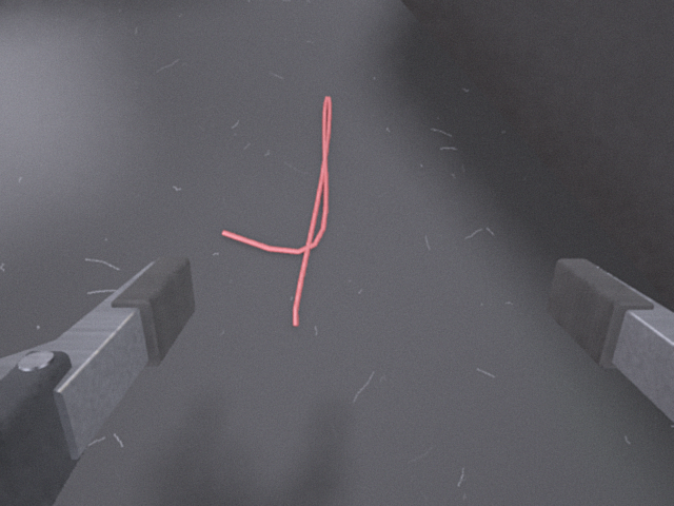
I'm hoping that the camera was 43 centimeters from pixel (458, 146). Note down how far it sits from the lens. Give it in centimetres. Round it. 34
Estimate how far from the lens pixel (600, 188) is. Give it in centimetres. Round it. 64
